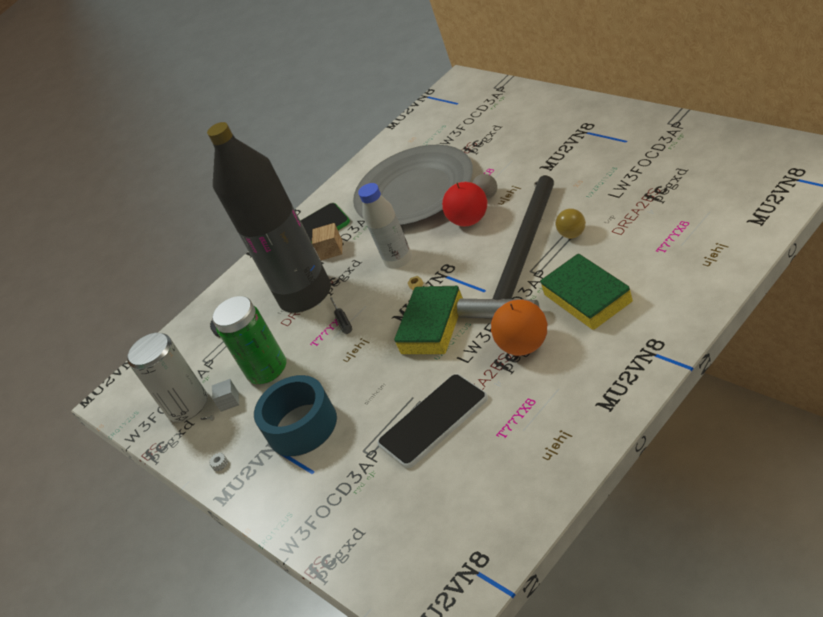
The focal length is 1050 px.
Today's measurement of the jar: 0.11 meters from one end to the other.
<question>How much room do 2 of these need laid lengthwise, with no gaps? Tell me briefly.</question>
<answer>Going by the figure you gave, it's 0.22 meters.</answer>
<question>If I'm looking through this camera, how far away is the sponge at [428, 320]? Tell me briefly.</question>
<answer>The scene depth at the sponge at [428, 320] is 1.18 meters.</answer>
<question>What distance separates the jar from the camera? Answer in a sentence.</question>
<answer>The distance between the lens and the jar is 1.18 meters.</answer>
